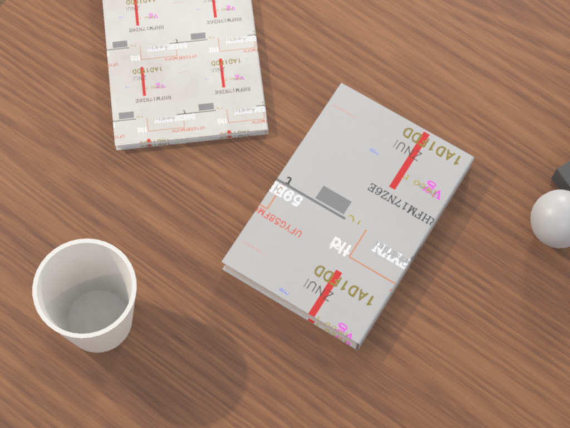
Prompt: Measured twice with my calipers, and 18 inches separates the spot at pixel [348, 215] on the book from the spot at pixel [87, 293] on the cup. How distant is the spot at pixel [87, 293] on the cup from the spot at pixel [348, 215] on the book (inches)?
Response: 18 inches

